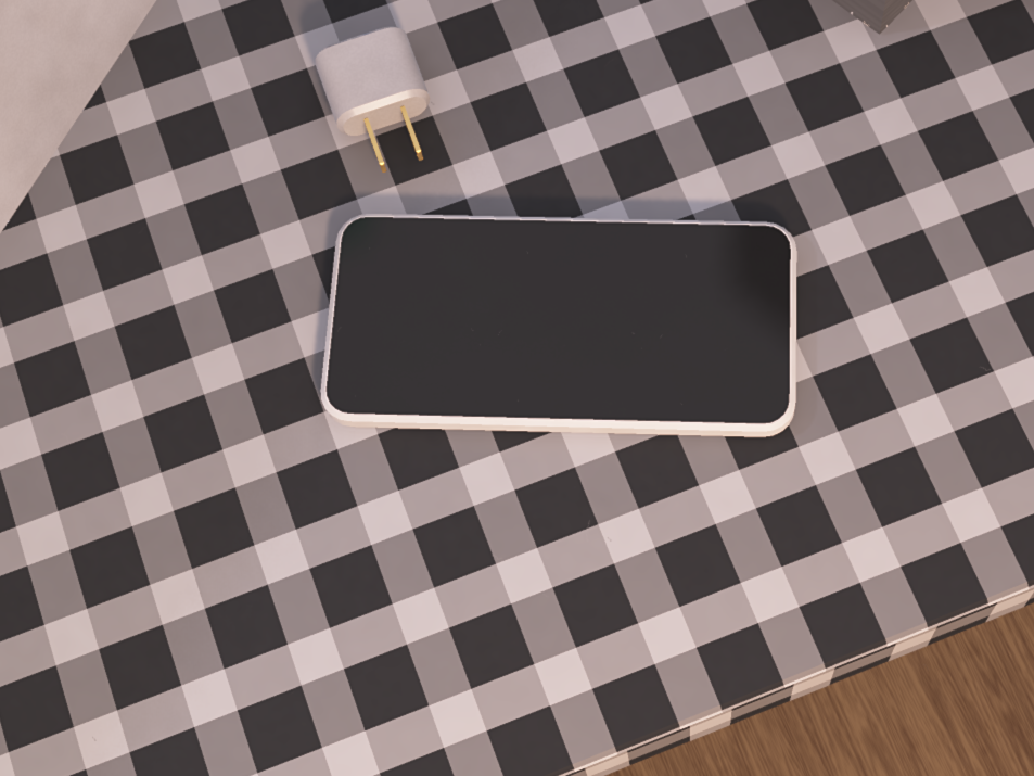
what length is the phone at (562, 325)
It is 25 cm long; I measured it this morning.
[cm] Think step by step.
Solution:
Real size ≈ 25.0 cm (as stated)
No estimate is needed, so the answer is 25.0 cm.
